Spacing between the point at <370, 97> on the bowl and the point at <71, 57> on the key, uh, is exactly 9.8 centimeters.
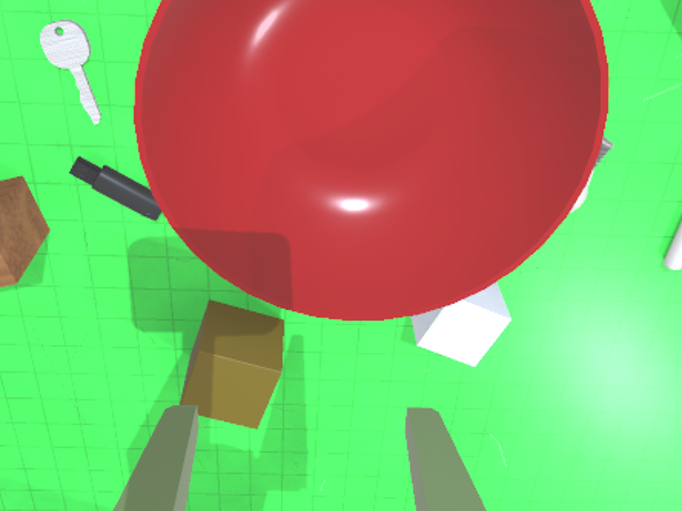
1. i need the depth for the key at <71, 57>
21.9 centimeters
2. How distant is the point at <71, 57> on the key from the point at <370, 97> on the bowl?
9.8 centimeters
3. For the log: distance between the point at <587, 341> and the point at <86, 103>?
21.6 centimeters
